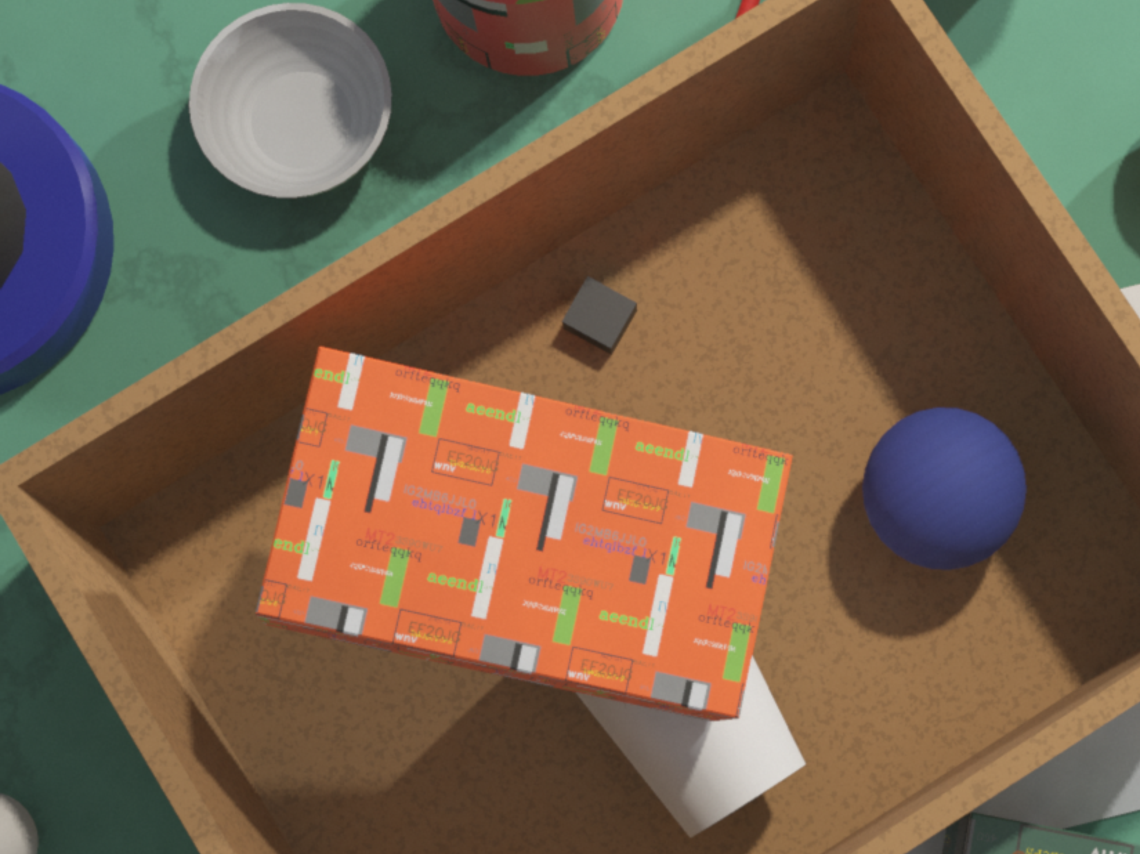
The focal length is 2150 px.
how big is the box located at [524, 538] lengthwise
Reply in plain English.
Looks like 0.175 meters.

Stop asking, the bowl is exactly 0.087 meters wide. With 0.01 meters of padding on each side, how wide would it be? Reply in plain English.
It works out to 0.107 meters.

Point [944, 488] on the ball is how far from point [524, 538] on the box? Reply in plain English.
Straight line: 0.186 meters.

